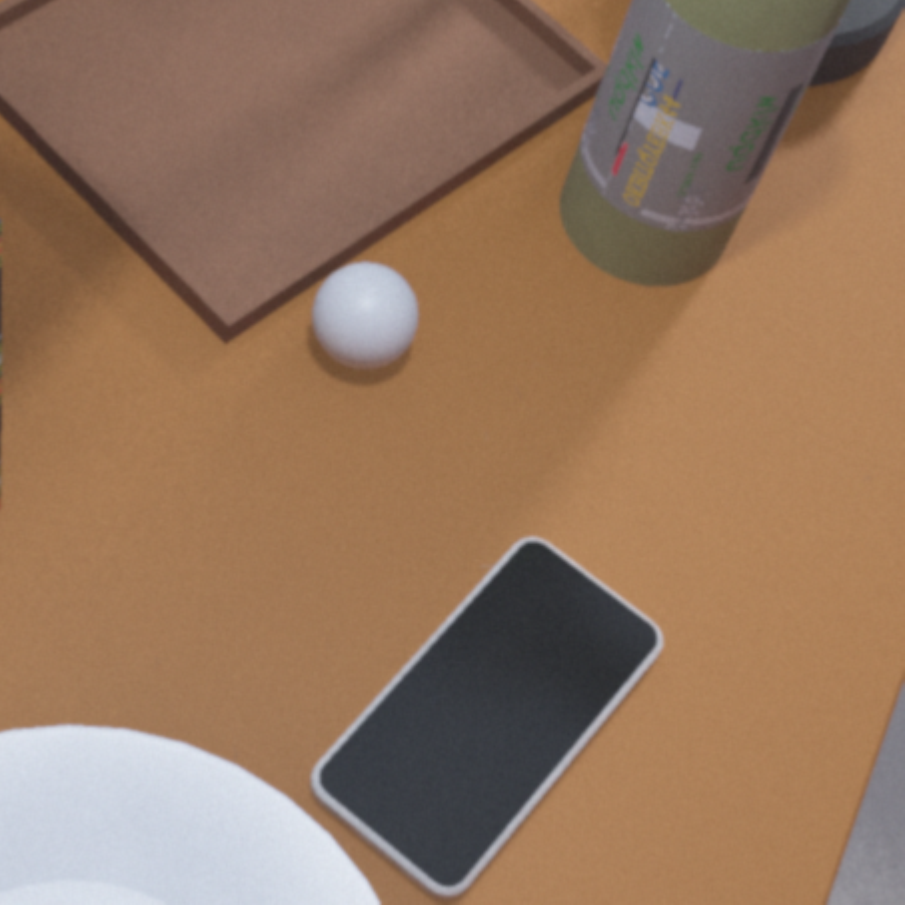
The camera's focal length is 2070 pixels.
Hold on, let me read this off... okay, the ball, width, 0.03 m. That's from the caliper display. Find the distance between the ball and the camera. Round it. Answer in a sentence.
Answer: That's 0.59 m.
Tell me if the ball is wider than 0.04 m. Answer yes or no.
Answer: no
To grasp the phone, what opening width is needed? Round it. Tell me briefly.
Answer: 0.05 m
